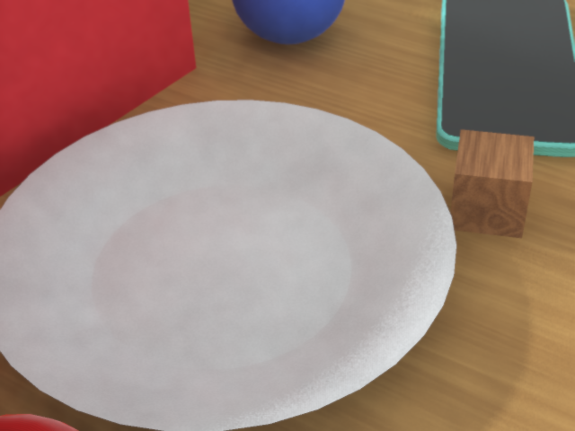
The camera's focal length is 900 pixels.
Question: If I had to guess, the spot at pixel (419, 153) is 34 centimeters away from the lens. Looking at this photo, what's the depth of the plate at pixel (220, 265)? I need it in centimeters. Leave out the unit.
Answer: 38.4

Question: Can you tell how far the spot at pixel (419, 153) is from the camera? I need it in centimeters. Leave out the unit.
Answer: 44.2

